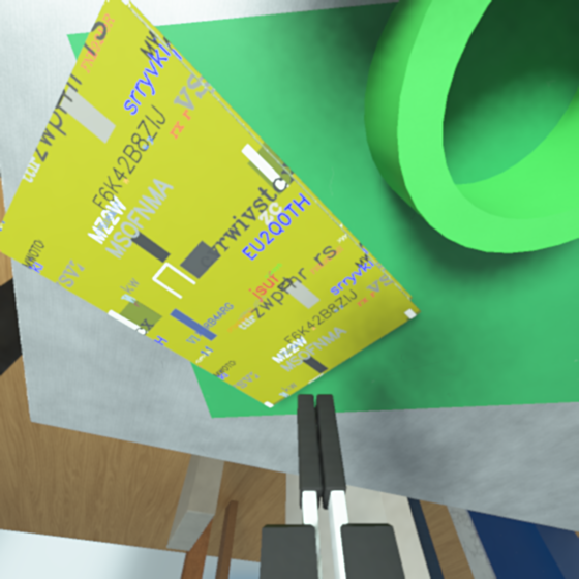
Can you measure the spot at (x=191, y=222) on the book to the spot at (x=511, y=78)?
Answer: approximately 15.1 cm
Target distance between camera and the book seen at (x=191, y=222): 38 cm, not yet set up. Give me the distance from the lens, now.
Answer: approximately 14.1 cm
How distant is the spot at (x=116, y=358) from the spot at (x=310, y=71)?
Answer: approximately 21.6 cm
